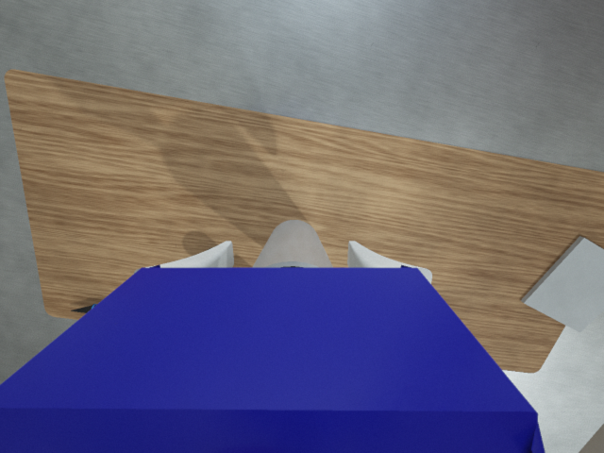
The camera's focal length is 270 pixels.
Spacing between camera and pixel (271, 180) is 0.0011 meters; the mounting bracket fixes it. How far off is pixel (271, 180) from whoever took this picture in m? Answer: 0.0011 meters can't be right. It looks like about 0.243 meters.
